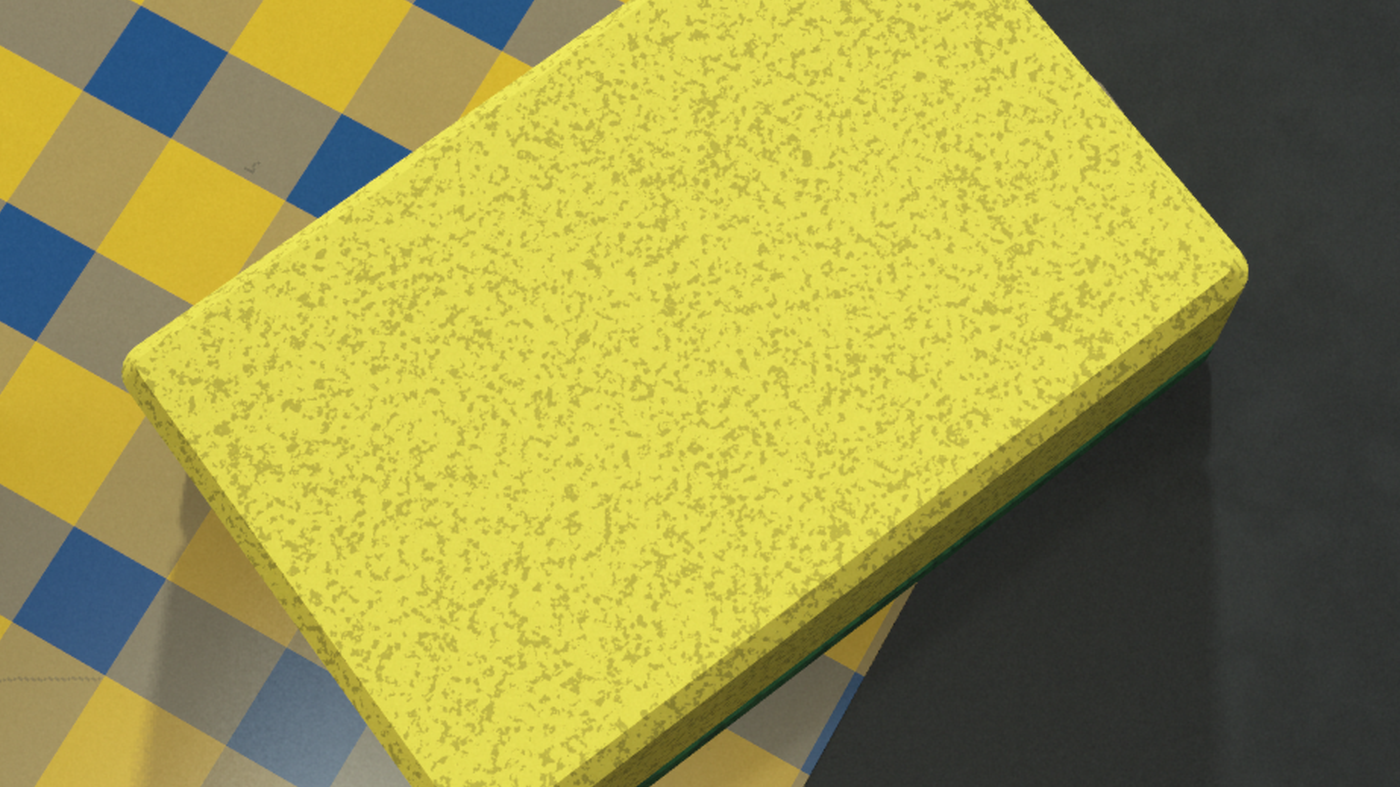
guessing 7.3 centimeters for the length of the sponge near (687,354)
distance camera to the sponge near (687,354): 25.2 centimeters
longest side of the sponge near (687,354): 9.6 centimeters
